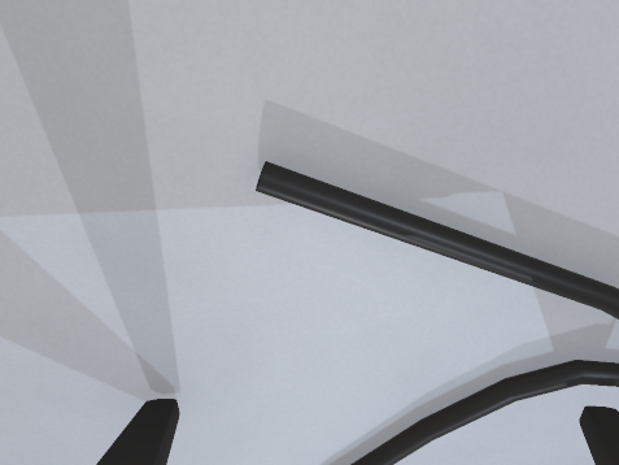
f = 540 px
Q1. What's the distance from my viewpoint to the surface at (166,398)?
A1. approx. 11.8 centimetres

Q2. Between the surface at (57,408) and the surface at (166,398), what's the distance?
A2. approx. 2.4 centimetres

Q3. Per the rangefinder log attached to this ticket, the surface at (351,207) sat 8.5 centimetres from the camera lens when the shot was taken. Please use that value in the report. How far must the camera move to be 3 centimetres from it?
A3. 5.5 centimetres

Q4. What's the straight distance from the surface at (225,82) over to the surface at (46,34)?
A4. approx. 2.4 centimetres

